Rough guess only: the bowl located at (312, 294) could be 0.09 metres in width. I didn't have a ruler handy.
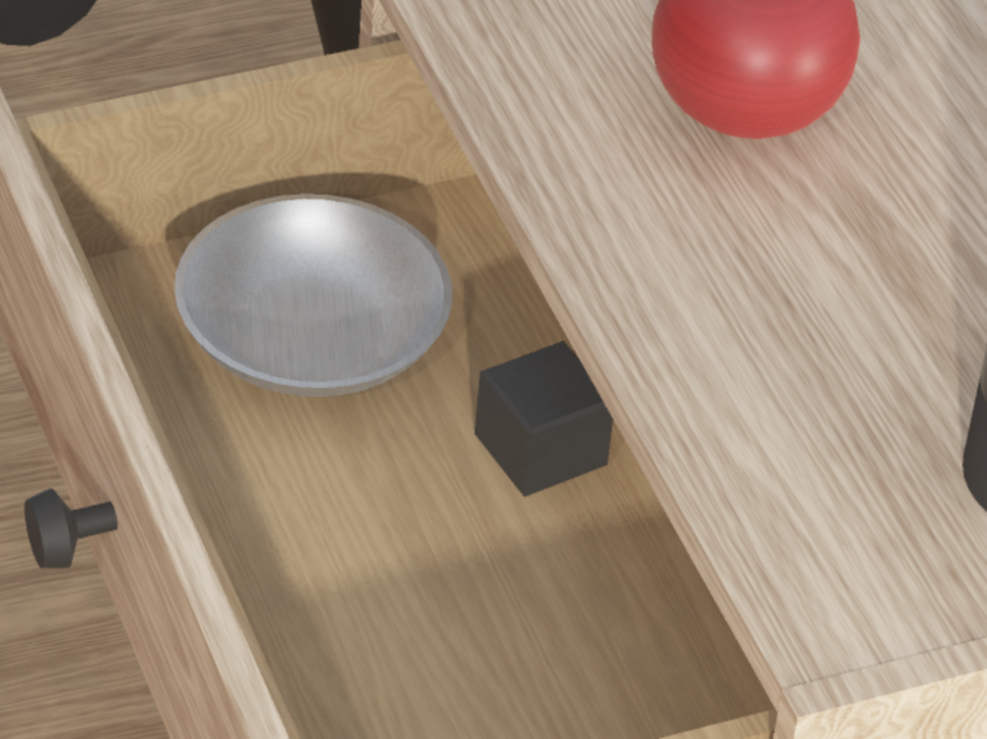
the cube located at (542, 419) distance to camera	1.41 metres
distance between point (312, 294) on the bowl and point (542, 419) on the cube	0.13 metres
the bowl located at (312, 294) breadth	0.1 metres
